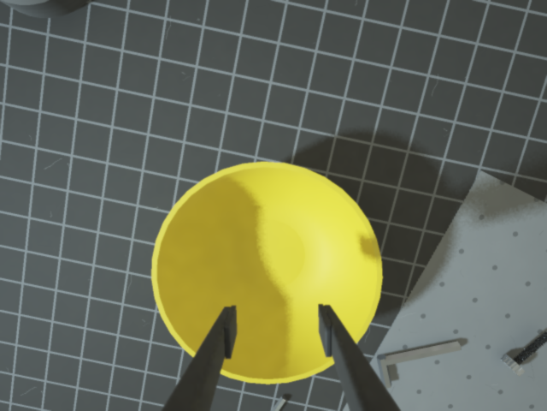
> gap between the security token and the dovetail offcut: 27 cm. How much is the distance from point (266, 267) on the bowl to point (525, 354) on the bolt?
20.1 cm
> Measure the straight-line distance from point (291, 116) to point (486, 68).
13.6 cm
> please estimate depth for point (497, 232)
22.3 cm
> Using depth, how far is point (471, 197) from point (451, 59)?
9.6 cm
